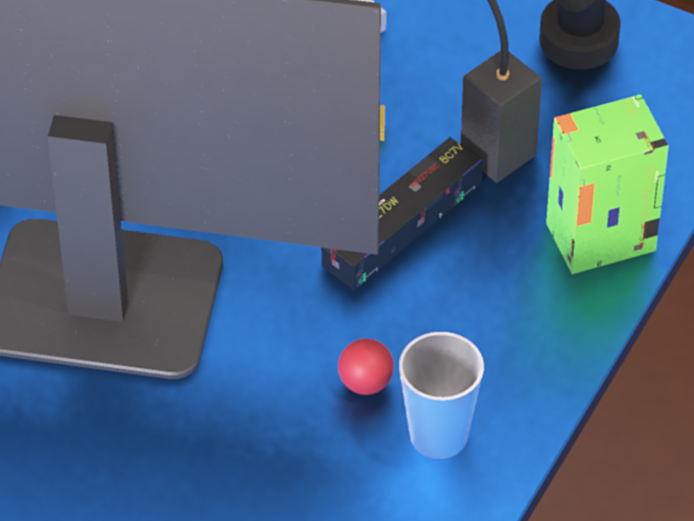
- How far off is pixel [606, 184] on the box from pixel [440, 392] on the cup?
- 0.26m
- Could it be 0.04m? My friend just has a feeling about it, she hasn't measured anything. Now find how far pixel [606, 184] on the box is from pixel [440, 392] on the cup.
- 0.26m
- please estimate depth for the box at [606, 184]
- 3.08m
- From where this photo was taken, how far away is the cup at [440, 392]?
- 3.05m
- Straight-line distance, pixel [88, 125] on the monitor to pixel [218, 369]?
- 0.31m
